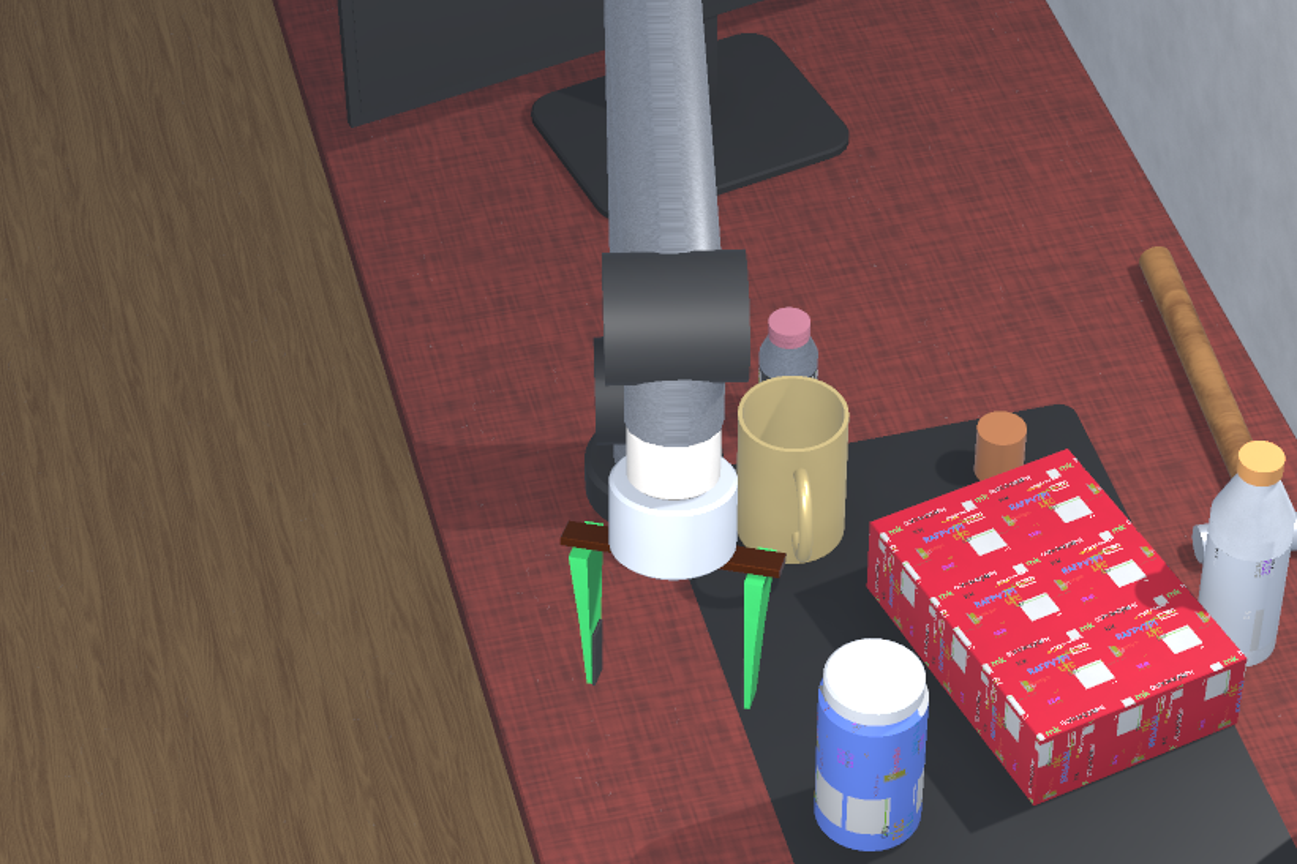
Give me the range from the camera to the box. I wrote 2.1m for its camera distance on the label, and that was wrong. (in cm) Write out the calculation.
Real span ≈ 23.2 cm
Edge pixels: (956, 490), (1157, 754)
Span in the image = √((1157 − 956)² + (754 − 490)²) = 332 px
Focal length ≈ 3570 px
Depth = focal length × real span ÷ span in the image = 3570 × 23.2 ÷ 332 = 249.5 cm
